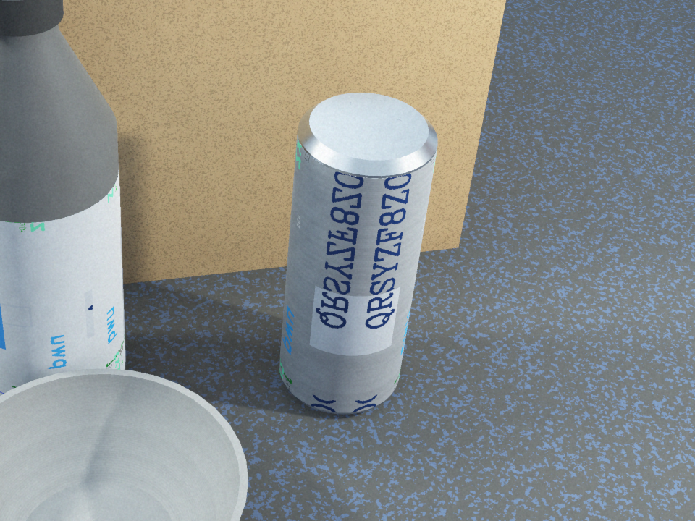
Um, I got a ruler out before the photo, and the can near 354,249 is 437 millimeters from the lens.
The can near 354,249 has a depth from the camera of 437 millimeters.
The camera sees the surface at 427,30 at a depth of 501 millimeters.
